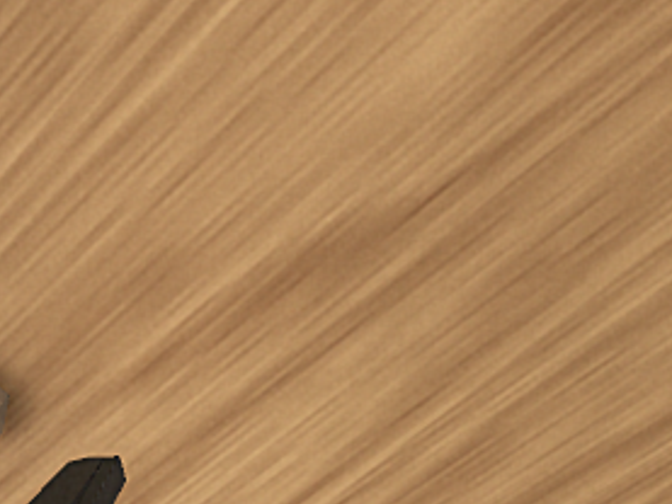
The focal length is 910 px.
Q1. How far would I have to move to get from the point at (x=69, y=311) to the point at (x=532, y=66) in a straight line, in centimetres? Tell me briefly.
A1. Around 8.9 centimetres.

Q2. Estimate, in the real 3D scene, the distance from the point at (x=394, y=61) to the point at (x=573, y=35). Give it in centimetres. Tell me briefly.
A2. Around 2.7 centimetres.

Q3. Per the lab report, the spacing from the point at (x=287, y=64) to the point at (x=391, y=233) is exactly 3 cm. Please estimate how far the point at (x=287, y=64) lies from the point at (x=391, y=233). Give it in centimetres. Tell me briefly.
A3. According to the information above, 3 centimetres.

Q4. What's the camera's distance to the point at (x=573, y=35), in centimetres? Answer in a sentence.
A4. The depth is 13 centimetres.

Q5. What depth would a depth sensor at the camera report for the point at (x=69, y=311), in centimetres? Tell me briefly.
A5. Depth: 16.3 centimetres.

